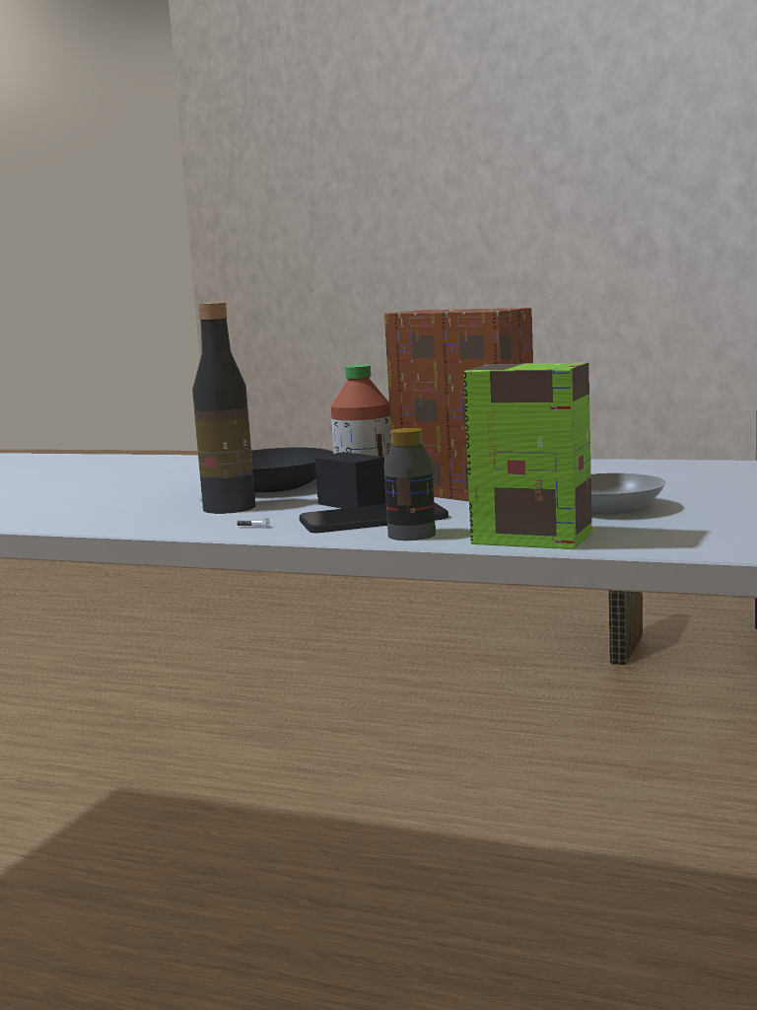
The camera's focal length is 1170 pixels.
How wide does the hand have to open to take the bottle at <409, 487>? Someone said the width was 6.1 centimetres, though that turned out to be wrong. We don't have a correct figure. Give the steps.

Depth ≈ 112.6 cm
Endpoints: (386, 485), (433, 483)
Size in the image = √((433 - 386)² + (485 - 483)²) = 47 px
True size = depth · size in the image / focal length = 112.6 · 47 / 1170 = 4.5 cm
